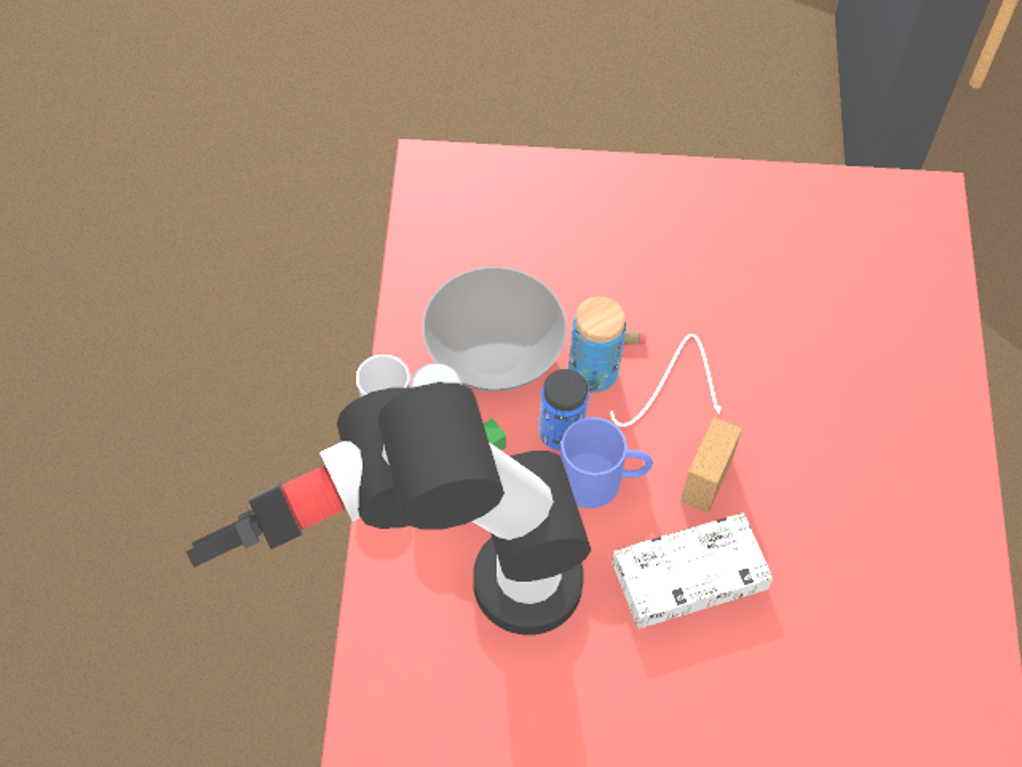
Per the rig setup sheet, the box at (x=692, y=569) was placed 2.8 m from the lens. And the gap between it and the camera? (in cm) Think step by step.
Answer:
Depth = 280.0 cm (given)
Answer: 280.0 cm
